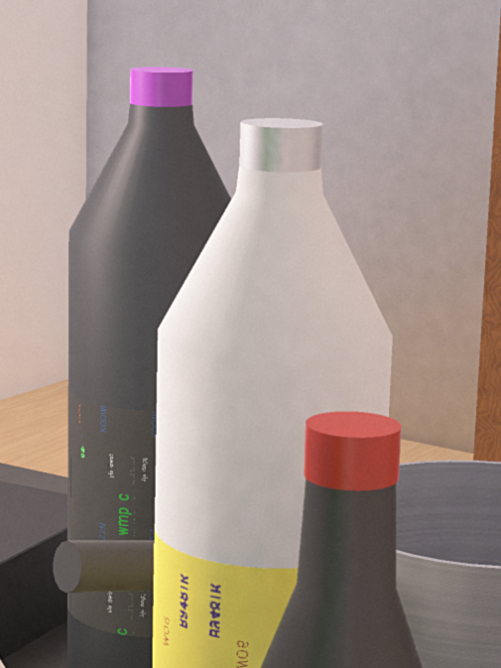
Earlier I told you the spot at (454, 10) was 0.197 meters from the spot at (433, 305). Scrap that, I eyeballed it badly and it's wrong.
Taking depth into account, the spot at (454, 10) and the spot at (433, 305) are 0.712 meters apart.
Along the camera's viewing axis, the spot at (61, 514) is 1.021 meters out.
